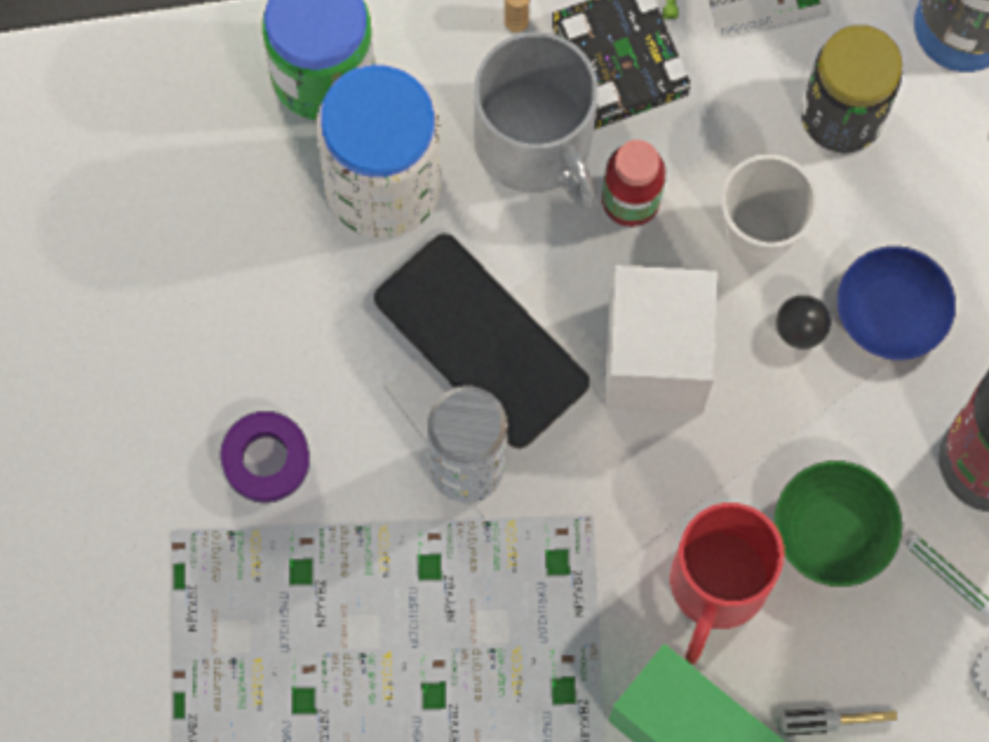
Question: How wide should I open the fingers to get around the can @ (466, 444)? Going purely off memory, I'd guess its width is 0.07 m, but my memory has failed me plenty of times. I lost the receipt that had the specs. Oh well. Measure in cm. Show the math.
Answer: Depth ≈ 192.3 cm
Edges: (428, 444), (503, 444)
Apparent size = 503 - 428 = 75 px
Focal length ≈ 2900 px
Actual size = depth × apparent size / focal length = 192.3 × 75 / 2900 = 5.0 cm
